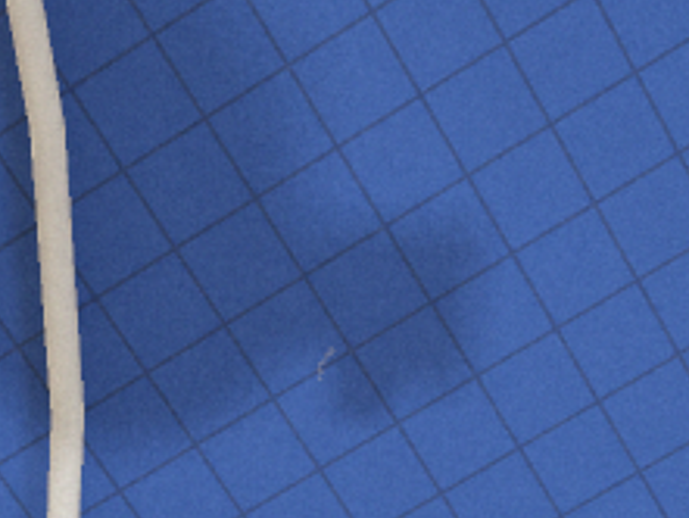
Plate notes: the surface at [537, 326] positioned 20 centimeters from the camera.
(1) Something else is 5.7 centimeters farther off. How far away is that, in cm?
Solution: 25.7 centimeters
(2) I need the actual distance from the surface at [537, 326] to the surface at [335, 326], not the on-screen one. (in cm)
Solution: 3.2 centimeters
